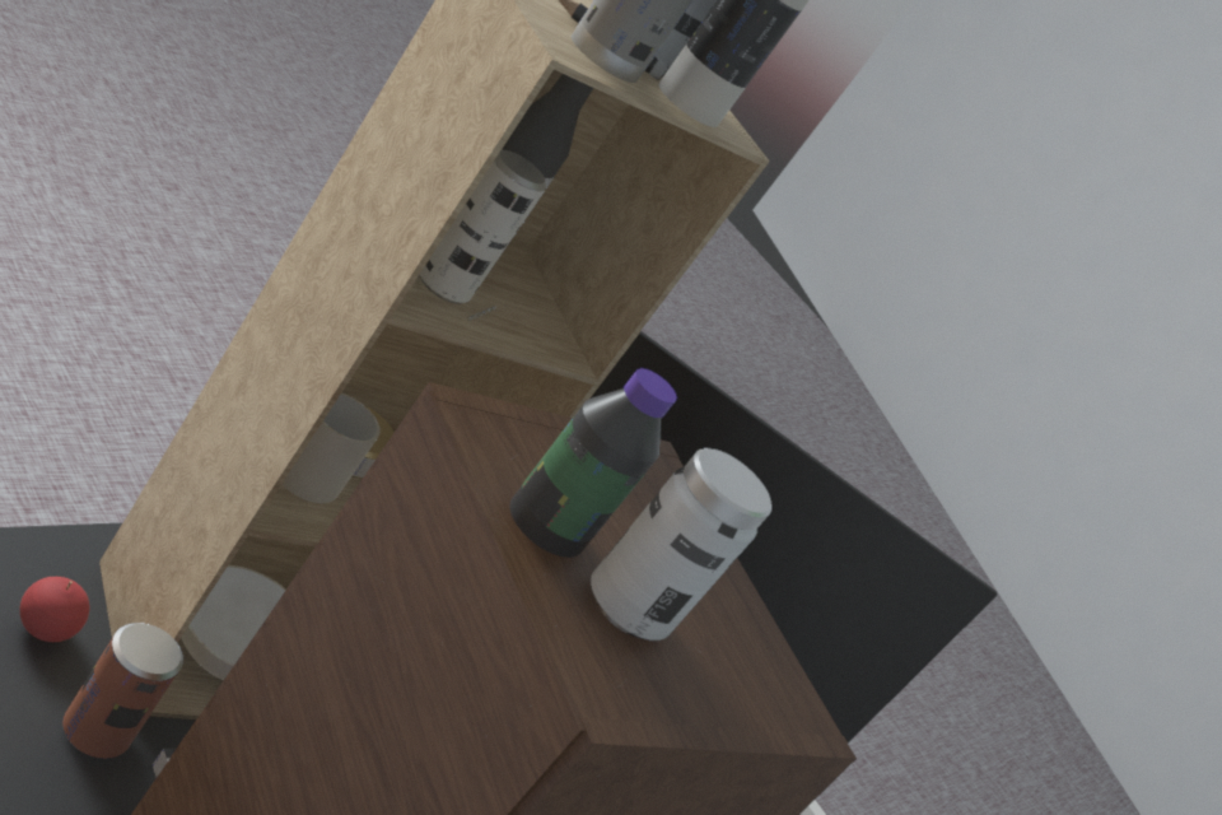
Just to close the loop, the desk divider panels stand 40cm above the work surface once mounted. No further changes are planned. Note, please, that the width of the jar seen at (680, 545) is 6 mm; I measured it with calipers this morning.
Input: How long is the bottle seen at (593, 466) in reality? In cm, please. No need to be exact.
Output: ~13cm
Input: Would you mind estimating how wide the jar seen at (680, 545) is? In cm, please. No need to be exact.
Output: 6 mm can't be right. It looks like about 6cm.
